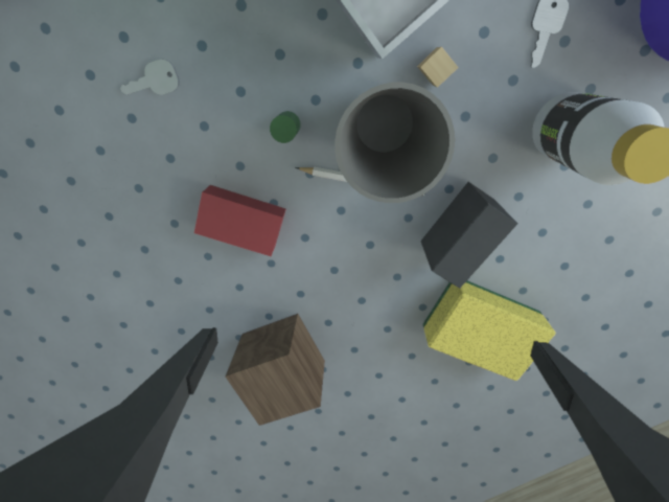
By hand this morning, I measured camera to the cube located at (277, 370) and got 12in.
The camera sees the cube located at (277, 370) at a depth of 12in.
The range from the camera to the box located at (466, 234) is 10.2in.
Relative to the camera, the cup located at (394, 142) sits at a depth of 11.1in.
